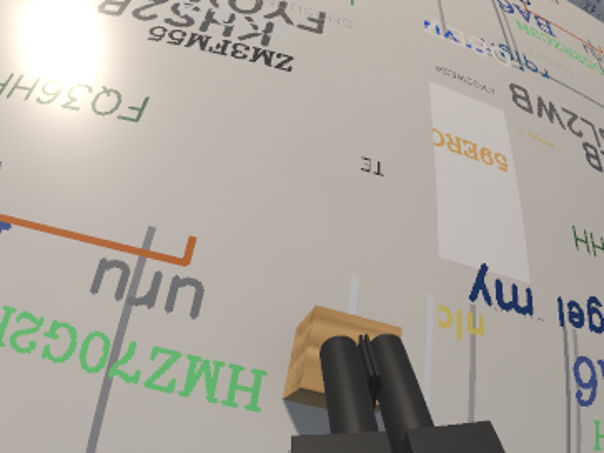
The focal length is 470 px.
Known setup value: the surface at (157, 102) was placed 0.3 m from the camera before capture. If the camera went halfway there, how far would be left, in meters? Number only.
0.15

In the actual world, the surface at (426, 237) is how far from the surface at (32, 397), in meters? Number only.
0.252

